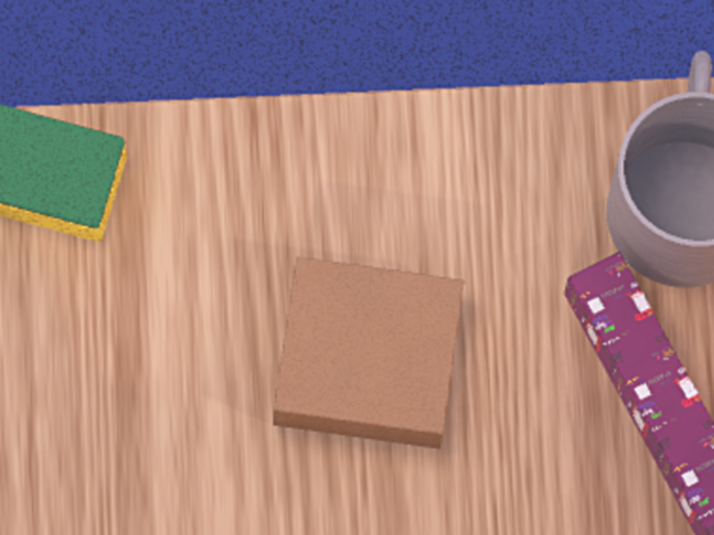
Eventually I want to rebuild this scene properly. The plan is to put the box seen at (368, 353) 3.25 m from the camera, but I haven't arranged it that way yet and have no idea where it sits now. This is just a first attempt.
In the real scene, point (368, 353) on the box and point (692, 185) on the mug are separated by 0.23 m, point to point.
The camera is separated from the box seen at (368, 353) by 2.39 m.
